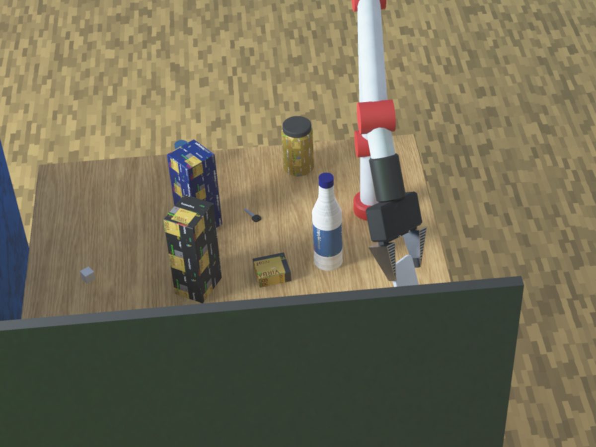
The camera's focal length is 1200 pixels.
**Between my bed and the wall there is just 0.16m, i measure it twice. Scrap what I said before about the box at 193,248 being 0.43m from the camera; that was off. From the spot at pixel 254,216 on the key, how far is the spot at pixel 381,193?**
roughly 0.57m

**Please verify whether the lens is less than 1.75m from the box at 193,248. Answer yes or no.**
no

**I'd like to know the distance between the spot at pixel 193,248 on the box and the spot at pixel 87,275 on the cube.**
roughly 0.28m

